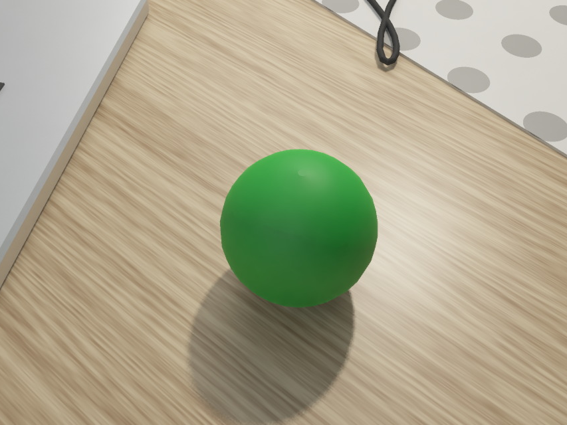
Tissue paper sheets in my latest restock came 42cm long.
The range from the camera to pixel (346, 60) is 35.1cm.
